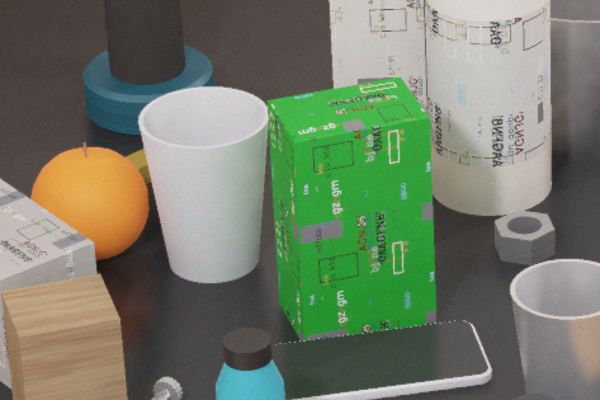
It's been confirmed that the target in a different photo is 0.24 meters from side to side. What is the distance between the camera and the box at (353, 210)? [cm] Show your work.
Actual span ≈ 10.8 cm
Edges: (274, 214), (432, 204)
Span in the image = √((432 - 274)² + (214 - 204)²) = 158 px
Focal length ≈ 3410 px
Depth = focal length × actual span / span in the image = 3410 × 10.8 / 158 = 233.1 cm
